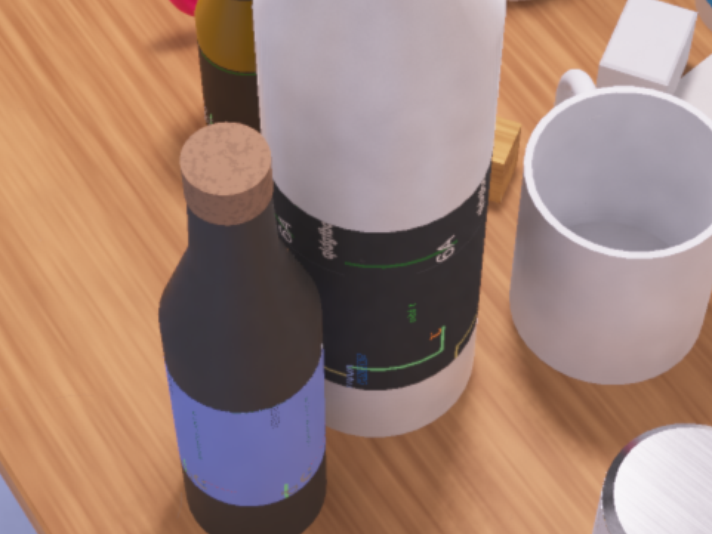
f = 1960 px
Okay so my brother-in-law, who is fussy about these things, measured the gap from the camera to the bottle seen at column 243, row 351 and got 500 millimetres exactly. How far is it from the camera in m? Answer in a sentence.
It's 0.5 meters away.
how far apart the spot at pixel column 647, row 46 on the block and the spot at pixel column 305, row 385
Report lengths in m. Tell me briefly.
0.206 meters
